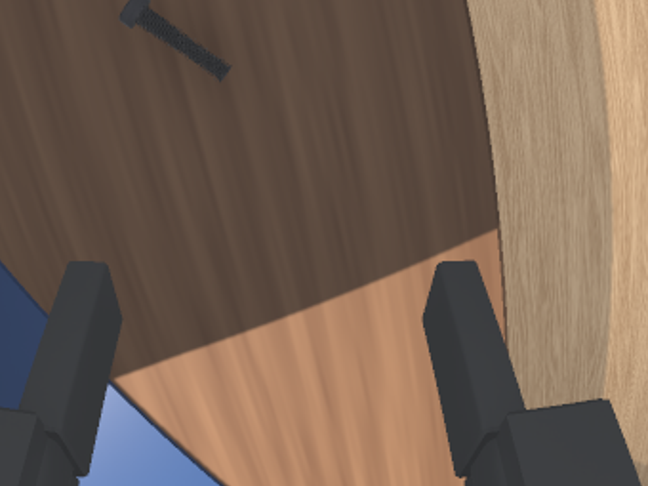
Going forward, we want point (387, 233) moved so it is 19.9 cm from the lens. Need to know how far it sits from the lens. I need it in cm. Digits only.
14.6
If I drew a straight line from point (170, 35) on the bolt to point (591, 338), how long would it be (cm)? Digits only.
141.2
